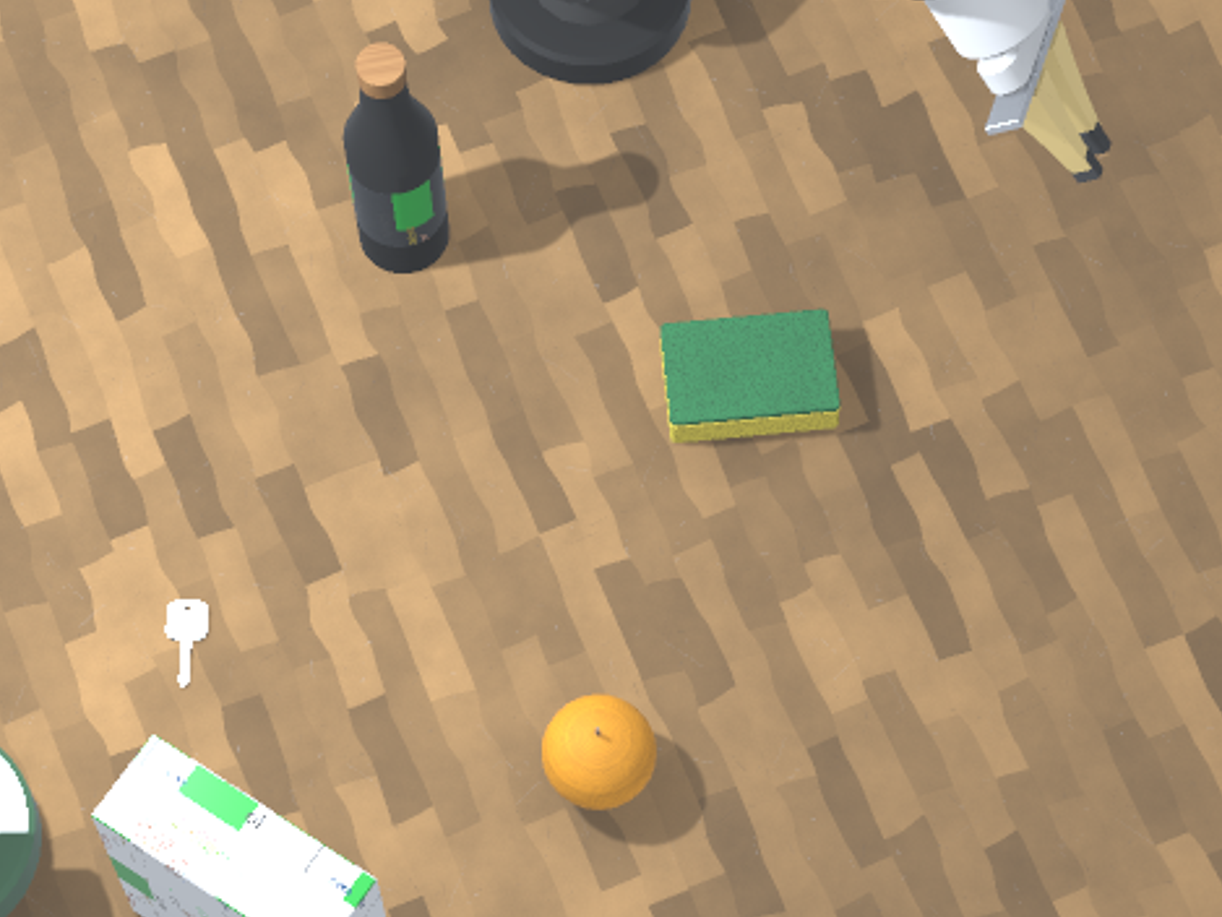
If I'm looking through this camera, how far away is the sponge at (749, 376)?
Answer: The distance from the camera to the sponge at (749, 376) is 2.48m.
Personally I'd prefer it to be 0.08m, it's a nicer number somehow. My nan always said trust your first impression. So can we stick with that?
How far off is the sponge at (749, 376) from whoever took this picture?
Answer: The camera depth at the sponge at (749, 376) is 2.48m.
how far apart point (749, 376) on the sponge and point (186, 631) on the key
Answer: Measured point to point, point (749, 376) on the sponge and point (186, 631) on the key are 0.39m apart.
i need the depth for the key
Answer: In camera coordinates, the key has a depth of 2.44m.
